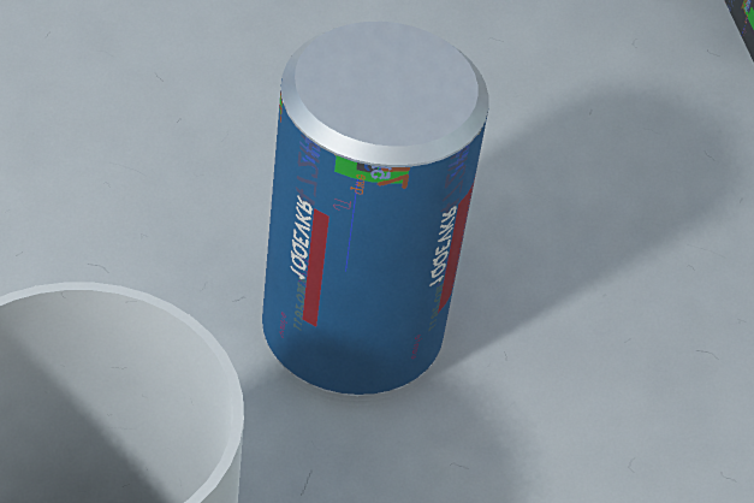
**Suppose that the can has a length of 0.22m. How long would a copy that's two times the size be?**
0.44m

